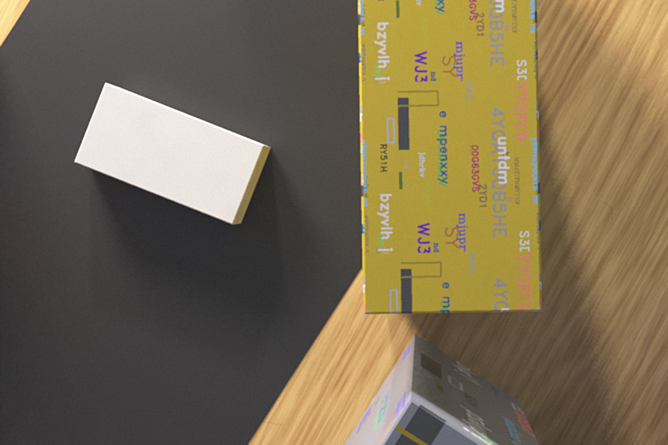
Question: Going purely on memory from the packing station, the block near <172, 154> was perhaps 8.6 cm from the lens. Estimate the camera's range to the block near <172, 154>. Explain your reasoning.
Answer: Real size ≈ 4.0 cm
Endpoints: (157, 194), (188, 115)
Size in pixels = √((188 - 157)² + (194 - 115)²) = 85 px
Focal length ≈ 1390 px
Depth = focal length × real size / size in pixels = 1390 × 4.0 / 85 = 65.4 cm
